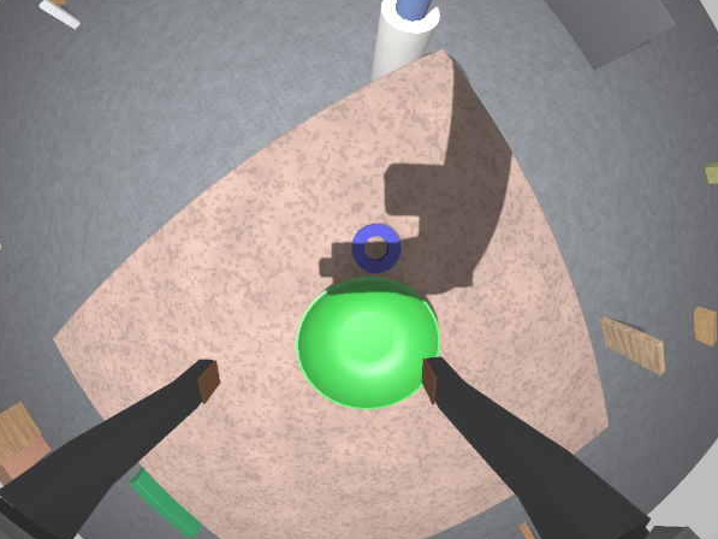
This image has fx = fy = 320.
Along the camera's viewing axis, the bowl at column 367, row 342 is 44.9 cm out.
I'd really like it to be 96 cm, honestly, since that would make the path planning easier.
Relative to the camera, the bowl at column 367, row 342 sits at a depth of 44.9 cm.
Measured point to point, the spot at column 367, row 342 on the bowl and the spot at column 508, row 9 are 178.7 cm apart.
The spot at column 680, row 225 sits 133.7 cm from the camera.
